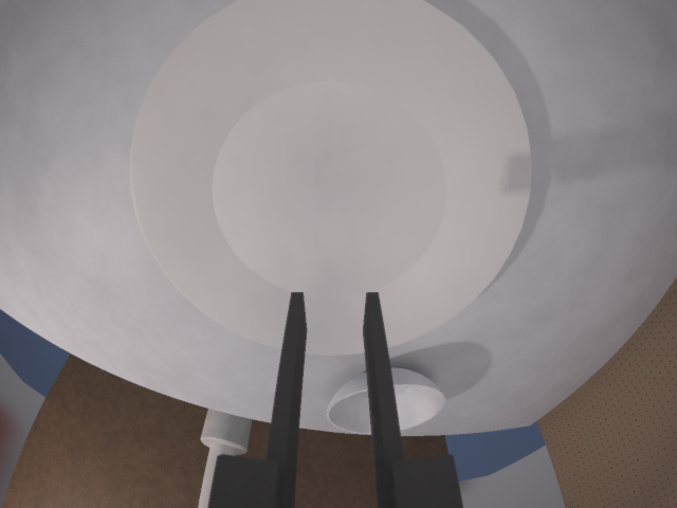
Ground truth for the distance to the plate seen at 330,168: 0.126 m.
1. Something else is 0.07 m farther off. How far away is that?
0.196 m
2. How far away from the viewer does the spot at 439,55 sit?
0.09 m
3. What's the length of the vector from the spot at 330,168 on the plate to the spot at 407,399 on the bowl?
0.215 m
